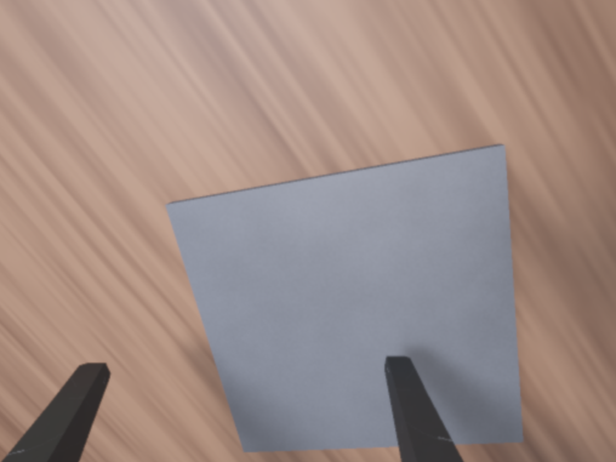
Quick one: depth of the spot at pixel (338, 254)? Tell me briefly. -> Maybe 0.12 m.
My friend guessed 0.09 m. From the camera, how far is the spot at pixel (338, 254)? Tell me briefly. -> 0.12 m or so.
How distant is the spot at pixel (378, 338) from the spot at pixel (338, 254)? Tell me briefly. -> About 0.03 m, straight-line.
